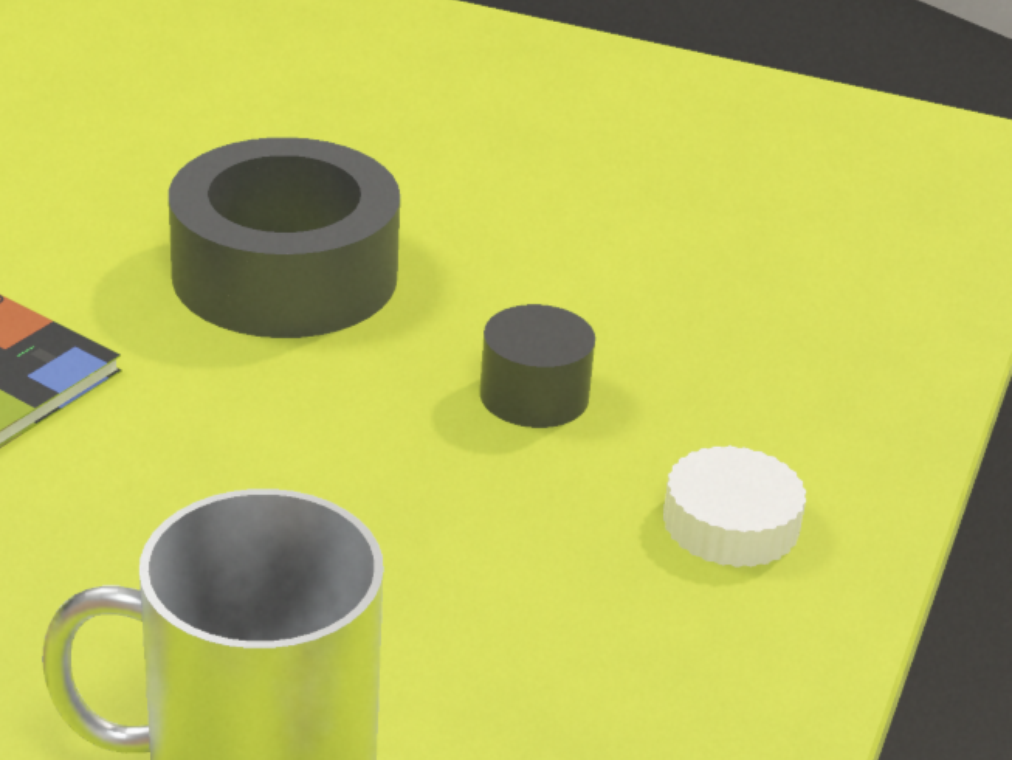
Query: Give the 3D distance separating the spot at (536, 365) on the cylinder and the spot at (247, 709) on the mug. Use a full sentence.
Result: A string stretched from the spot at (536, 365) on the cylinder to the spot at (247, 709) on the mug would measure 0.3 meters.
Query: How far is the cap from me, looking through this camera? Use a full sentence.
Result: The camera sees the cap at a depth of 0.85 meters.
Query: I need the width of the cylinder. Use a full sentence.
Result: The physical width of the cylinder comes out to 0.05 meters.
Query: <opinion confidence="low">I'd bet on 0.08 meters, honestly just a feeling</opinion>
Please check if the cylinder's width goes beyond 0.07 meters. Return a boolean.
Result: false
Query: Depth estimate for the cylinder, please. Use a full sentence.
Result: Seen from the camera, the cylinder lies at a depth of 0.91 meters.
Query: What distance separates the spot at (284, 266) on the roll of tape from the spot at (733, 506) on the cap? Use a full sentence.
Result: The distance from the spot at (284, 266) on the roll of tape to the spot at (733, 506) on the cap is 0.25 meters.
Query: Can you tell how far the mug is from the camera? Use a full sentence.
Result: The depth of the mug is 0.66 meters.
